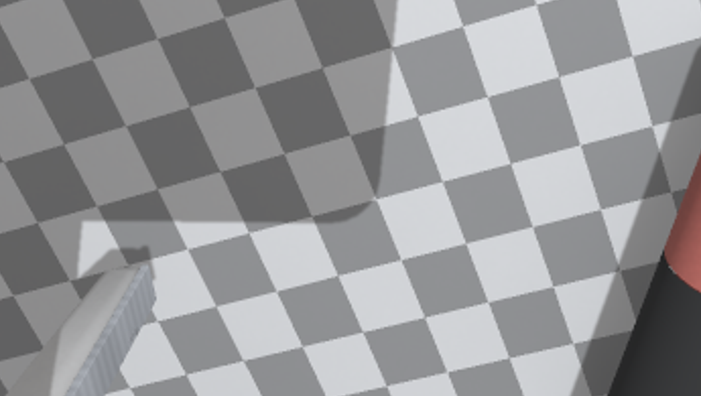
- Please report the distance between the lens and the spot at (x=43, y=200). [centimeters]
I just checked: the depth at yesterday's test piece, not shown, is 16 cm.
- Close to 15.3 centimetres.
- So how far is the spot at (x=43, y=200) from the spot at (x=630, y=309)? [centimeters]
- Around 8.2 centimetres.
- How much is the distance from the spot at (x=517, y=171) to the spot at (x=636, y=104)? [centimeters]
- The distance is about 1.8 centimetres.
